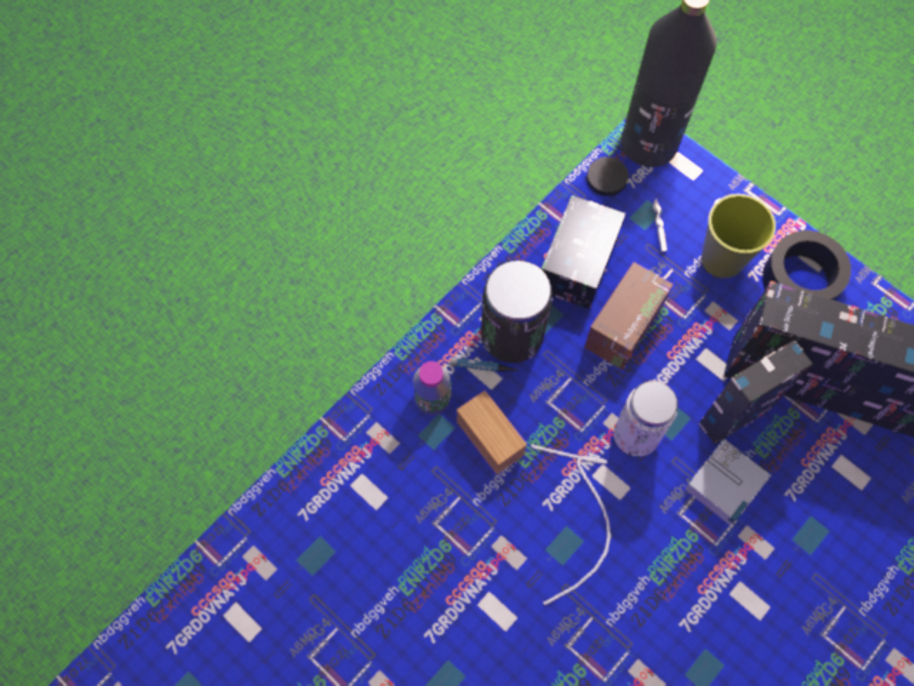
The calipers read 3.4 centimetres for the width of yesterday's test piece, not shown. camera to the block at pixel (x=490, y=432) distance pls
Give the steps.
Actual size ≈ 5.1 cm
Edges: (474, 444), (506, 420)
Apparent size = √((506 - 474)² + (444 - 420)²) = 40 px
Focal length ≈ 1010 px
Depth = focal length · actual size / apparent size = 1010 · 5.1 / 40 = 128.8 cm
